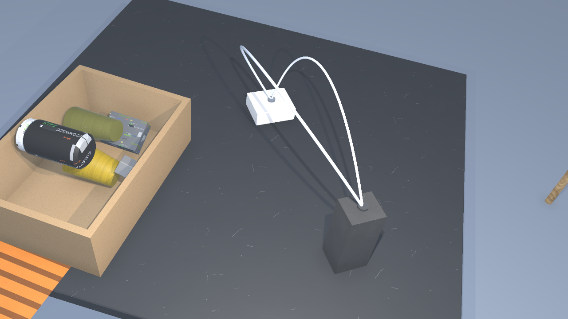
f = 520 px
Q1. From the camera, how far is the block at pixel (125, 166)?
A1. About 99.4cm

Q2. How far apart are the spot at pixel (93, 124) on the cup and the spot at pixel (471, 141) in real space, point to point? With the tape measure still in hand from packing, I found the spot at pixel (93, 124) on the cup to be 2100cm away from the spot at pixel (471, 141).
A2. It looks closer to 168cm, so I'd double-check that 2100cm.

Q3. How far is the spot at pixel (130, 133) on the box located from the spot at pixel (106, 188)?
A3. About 13.1cm

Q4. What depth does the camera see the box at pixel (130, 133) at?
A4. About 111.5cm

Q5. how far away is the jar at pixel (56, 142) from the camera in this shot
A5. About 93.5cm

